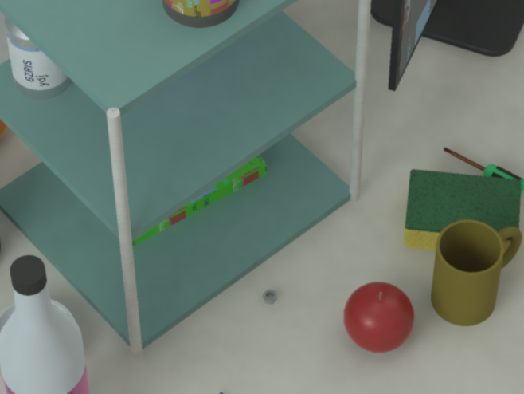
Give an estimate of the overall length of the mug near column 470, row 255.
0.3 feet
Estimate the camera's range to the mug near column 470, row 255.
6.5 feet
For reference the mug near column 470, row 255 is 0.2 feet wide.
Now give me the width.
0.2 feet
